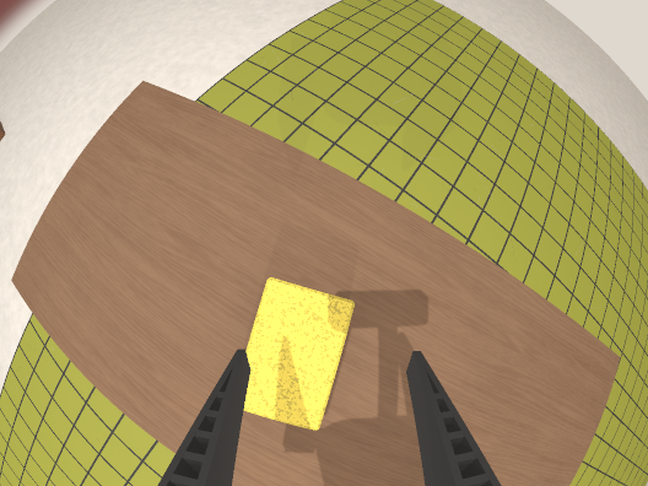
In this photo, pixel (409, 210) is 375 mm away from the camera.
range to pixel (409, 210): 375 mm
